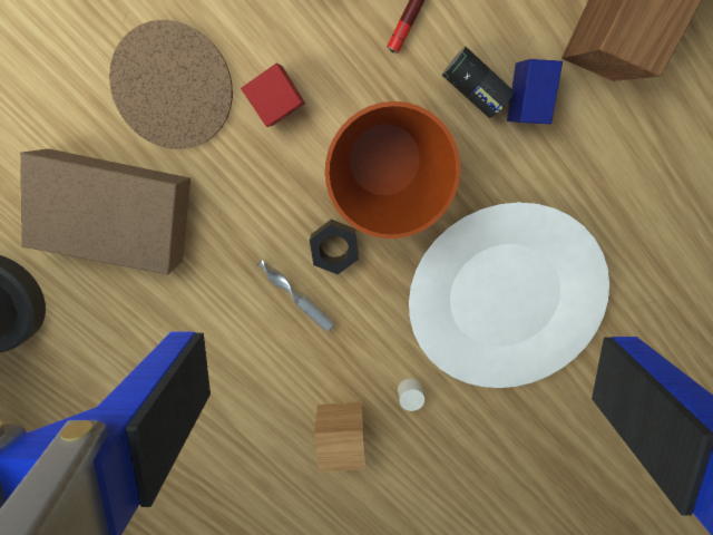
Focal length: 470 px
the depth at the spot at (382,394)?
~18.3 in.
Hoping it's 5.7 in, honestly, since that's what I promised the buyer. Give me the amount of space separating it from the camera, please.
~18.3 in.
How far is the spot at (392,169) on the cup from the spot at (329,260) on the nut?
~3.7 in.
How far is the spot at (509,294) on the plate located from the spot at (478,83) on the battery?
~7.3 in.
